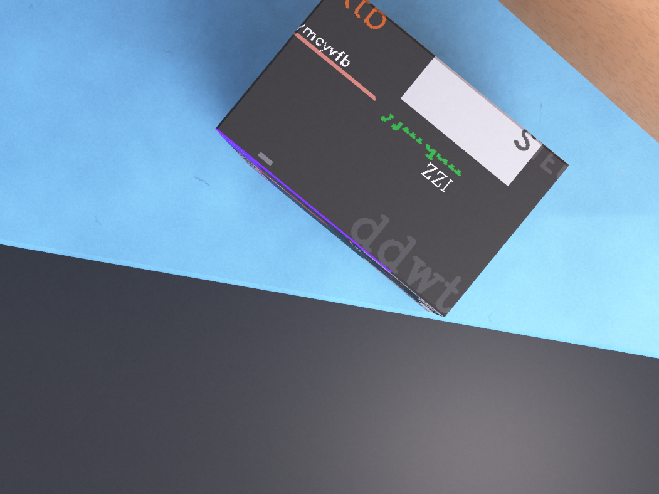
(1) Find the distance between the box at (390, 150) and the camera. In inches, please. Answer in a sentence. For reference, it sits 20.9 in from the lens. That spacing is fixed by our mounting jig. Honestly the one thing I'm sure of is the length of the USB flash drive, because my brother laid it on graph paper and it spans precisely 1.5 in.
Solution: The camera is 20.9 in from the box at (390, 150).
